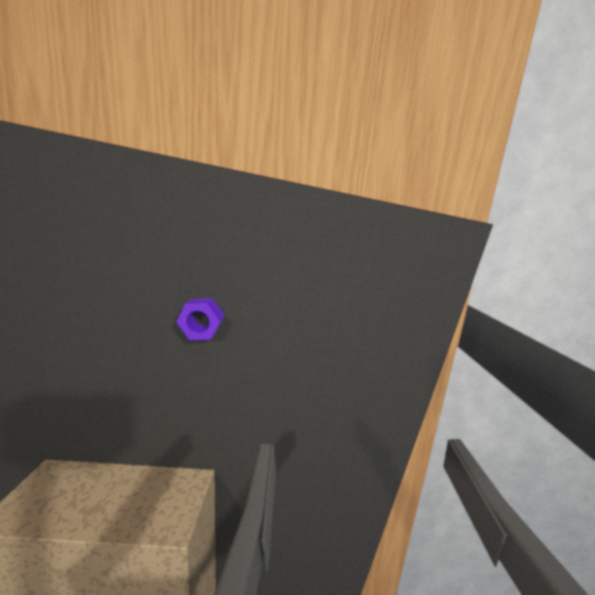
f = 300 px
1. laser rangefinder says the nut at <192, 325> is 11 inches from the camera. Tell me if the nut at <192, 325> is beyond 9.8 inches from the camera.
Yes.
